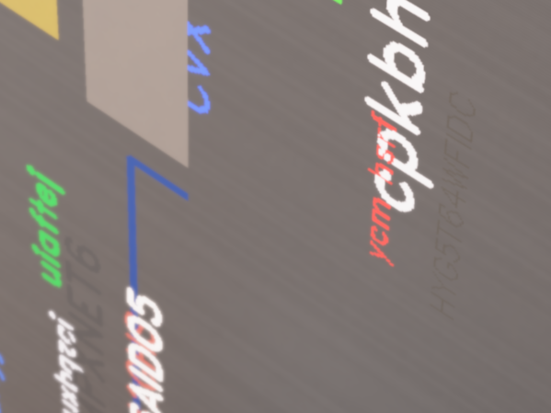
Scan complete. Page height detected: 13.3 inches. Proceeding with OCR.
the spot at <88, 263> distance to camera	17.1 inches.
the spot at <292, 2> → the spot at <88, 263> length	3.5 inches.
